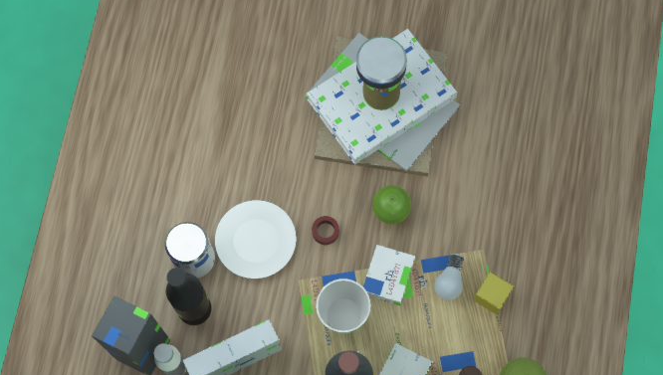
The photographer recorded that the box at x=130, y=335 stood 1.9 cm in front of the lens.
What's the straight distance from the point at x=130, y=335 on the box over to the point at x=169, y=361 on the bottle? Approximately 0.11 m
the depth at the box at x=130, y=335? 1.9 cm can't be right. It looks like about 1.92 m.
